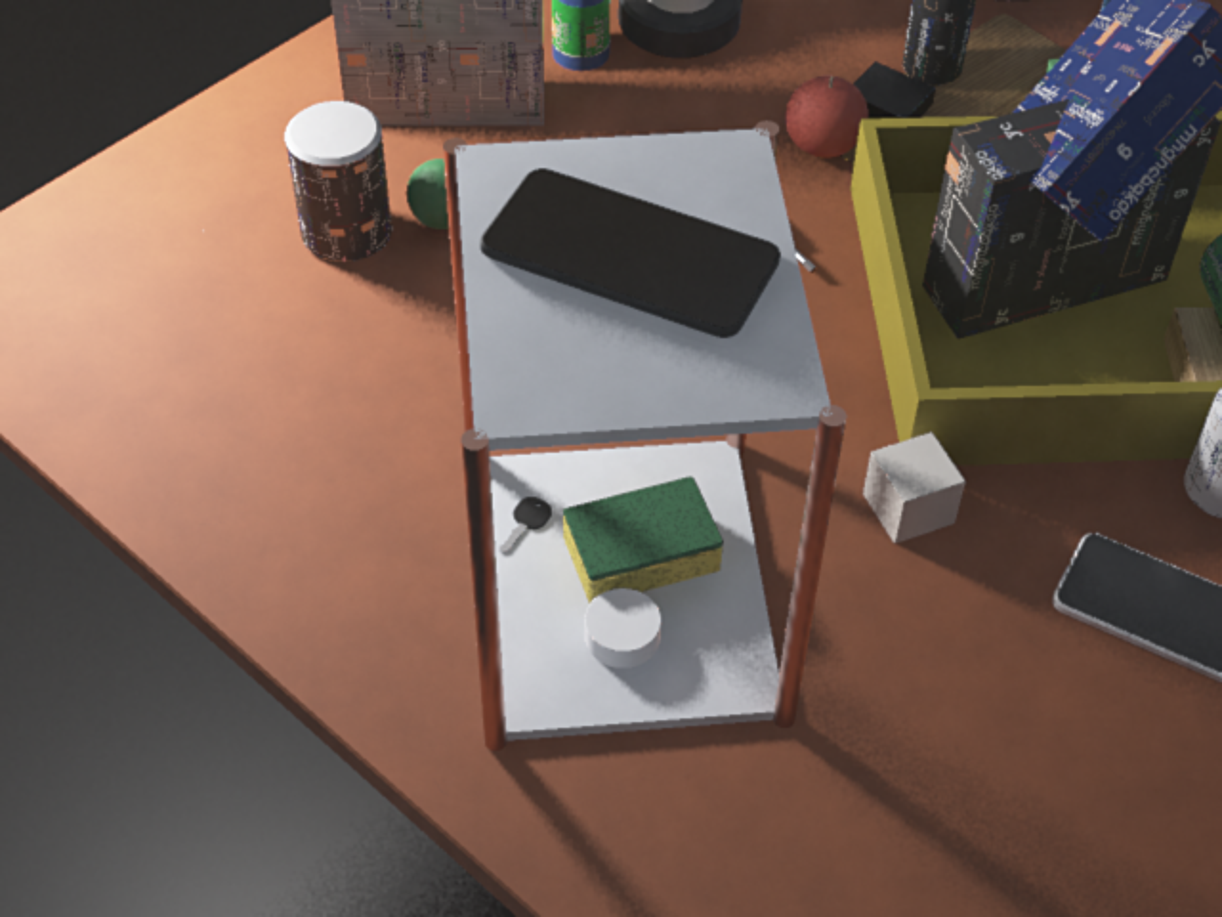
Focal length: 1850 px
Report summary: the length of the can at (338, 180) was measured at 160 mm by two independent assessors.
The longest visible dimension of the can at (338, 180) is 160 mm.
